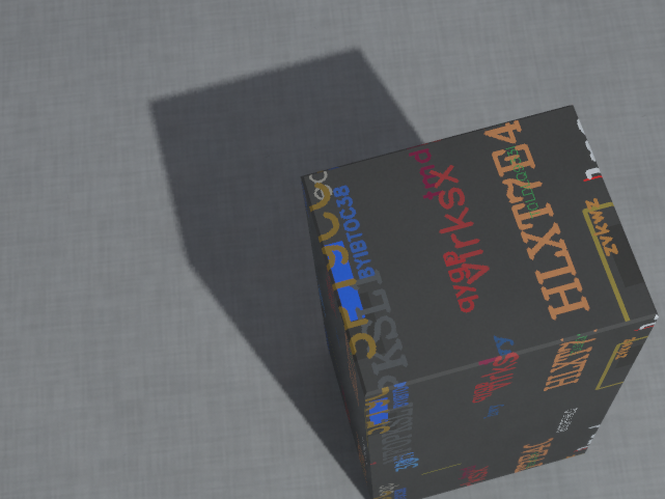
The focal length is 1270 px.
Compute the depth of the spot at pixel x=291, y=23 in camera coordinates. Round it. 53 centimeters.
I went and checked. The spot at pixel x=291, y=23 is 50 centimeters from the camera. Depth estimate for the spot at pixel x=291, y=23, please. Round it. 50 centimeters.
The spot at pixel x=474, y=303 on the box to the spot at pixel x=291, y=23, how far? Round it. 22 centimeters.
